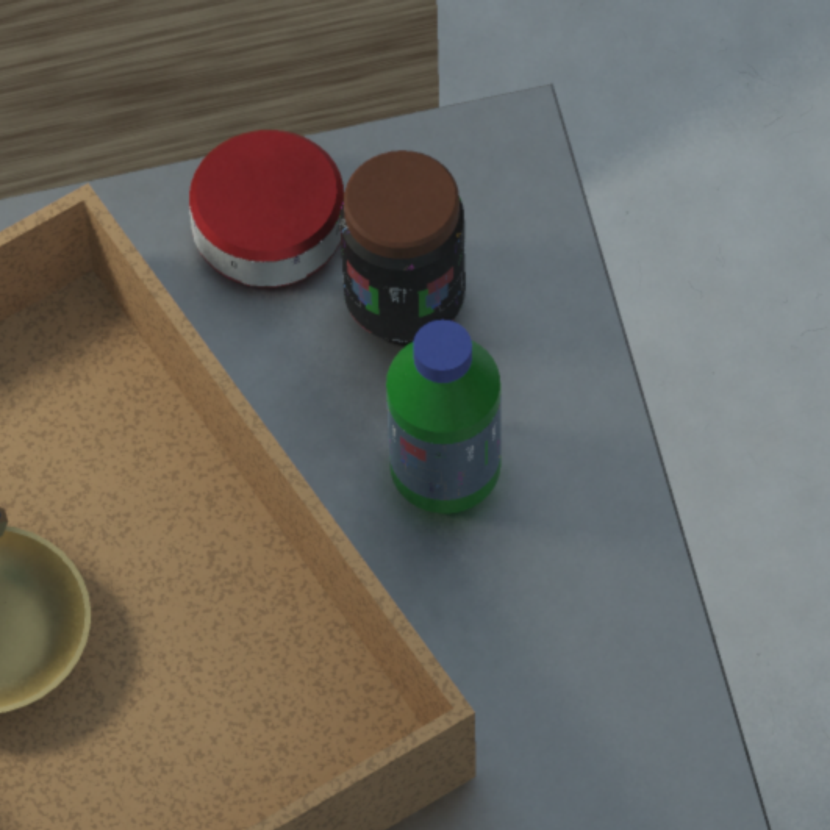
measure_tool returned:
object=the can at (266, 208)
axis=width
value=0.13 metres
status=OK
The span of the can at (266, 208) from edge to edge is 0.13 metres.
